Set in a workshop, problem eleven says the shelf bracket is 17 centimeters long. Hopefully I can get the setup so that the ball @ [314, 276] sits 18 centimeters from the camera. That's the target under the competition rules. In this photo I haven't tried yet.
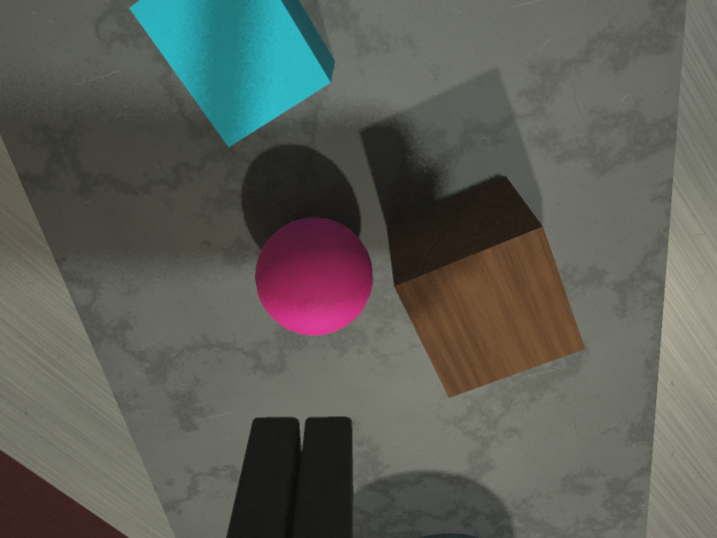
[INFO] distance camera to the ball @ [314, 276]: 20 centimeters
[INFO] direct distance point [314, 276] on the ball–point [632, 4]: 14 centimeters
